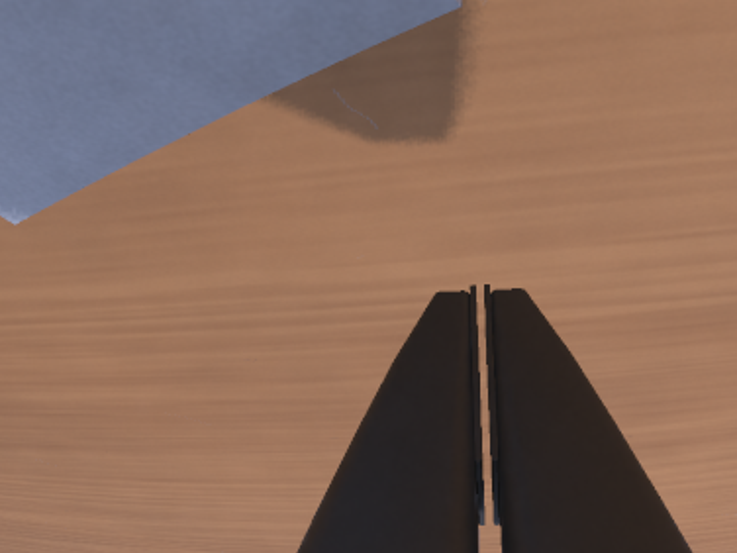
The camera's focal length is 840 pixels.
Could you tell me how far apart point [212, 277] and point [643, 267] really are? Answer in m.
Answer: 0.087 m
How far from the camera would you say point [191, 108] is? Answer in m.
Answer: 0.075 m
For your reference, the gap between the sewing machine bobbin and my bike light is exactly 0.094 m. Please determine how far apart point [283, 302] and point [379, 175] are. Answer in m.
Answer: 0.053 m
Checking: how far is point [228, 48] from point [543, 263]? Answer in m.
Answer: 0.104 m
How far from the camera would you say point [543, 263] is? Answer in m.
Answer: 0.159 m
